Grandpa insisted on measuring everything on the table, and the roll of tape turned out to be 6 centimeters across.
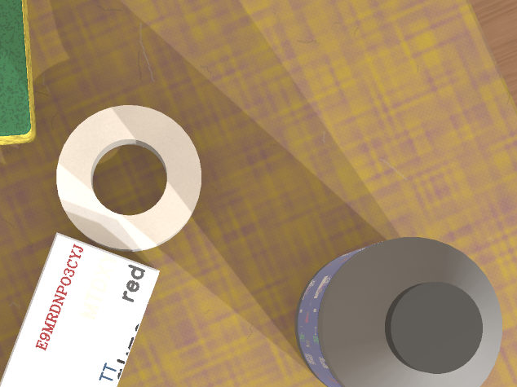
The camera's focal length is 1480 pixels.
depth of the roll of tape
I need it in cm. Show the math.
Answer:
Real span: about 6.0 cm (from the question)
Opposite edges: (56, 178), (201, 178)
Span in pixels = 201 - 56 = 145 px
Distance from the camera = focal length * real span / span in pixels = 1480 * 6.0 / 145 = 61.2 cm
